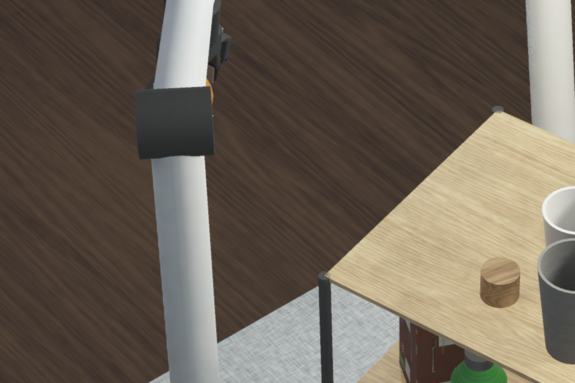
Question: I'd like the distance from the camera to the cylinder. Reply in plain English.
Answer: Estimated at 2.61 m.

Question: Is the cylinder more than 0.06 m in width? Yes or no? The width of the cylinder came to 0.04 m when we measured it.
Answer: No

